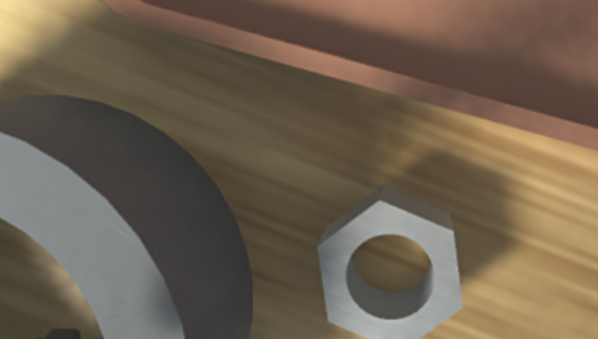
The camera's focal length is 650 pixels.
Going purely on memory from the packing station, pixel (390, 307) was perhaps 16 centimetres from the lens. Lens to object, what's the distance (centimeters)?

approx. 16.4 centimetres

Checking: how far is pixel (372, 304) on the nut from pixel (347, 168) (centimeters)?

approx. 3.4 centimetres

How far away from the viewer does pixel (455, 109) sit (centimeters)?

approx. 14.8 centimetres

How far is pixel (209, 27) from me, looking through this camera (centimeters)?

approx. 15.4 centimetres

